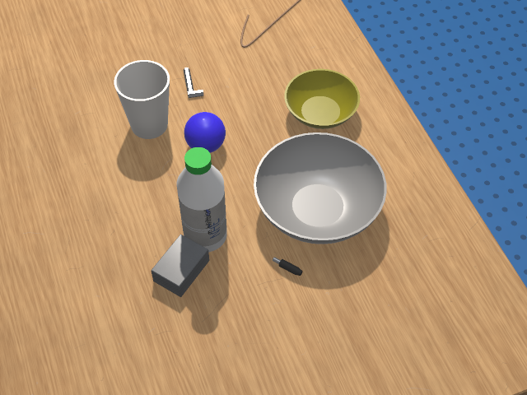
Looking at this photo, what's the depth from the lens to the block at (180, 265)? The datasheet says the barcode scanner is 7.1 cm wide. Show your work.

Physical span ≈ 6.7 cm
Edges: (163, 286), (196, 243)
Apparent span = √((196 − 163)² + (286 − 243)²) = 54 px
Focal length ≈ 820 px
Depth = focal length × physical span ÷ apparent span = 820 × 6.7 ÷ 54 = 101.7 cm
